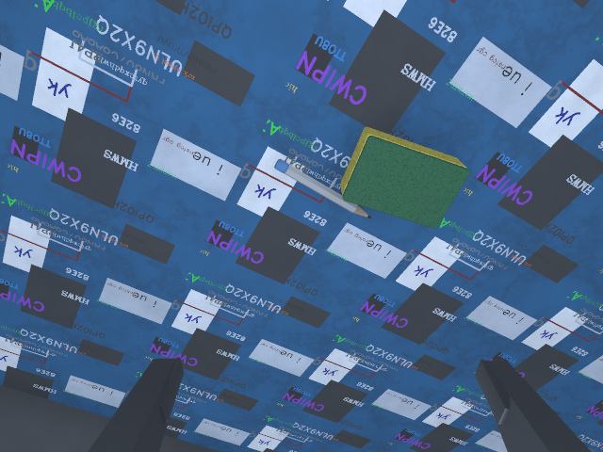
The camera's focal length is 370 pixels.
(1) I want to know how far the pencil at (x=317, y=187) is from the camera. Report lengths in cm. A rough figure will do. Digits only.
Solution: 36
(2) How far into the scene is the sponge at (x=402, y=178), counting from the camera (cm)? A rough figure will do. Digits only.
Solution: 33
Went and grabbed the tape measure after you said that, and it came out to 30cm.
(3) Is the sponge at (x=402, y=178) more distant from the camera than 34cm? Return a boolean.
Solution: False
